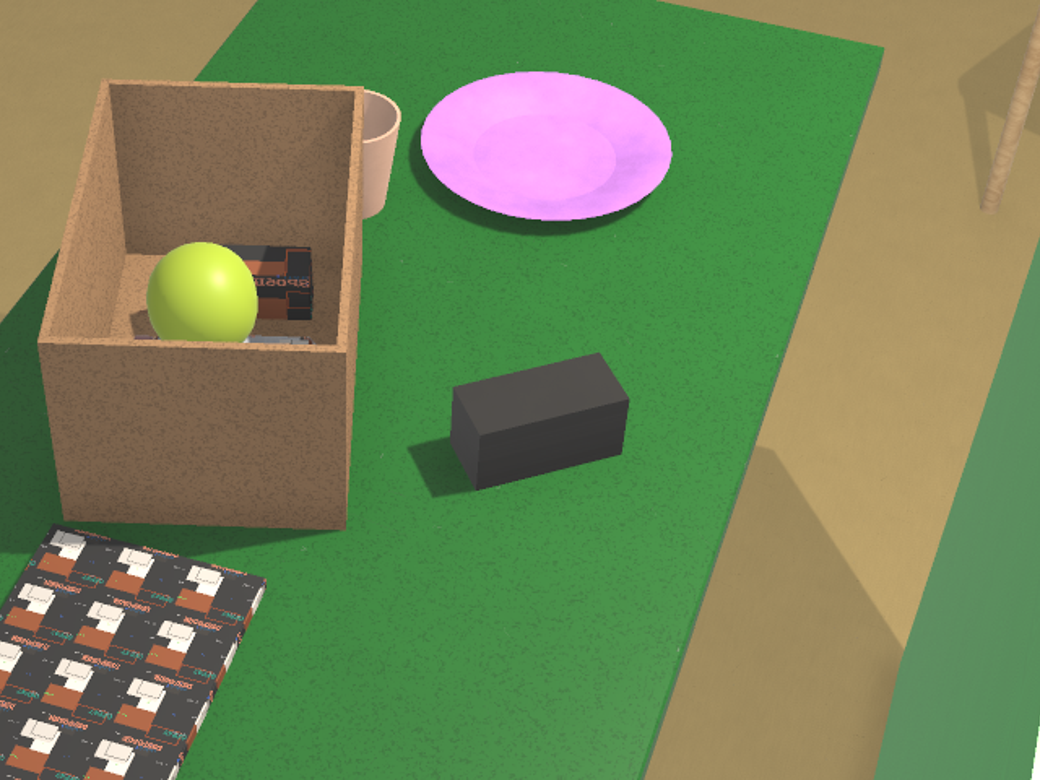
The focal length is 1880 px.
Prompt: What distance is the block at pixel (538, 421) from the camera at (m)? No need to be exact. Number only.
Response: 1.3

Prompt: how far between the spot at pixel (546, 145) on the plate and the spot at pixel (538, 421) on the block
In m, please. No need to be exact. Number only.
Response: 0.4

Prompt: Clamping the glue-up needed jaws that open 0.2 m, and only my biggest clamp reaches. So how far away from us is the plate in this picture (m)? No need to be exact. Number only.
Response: 1.7

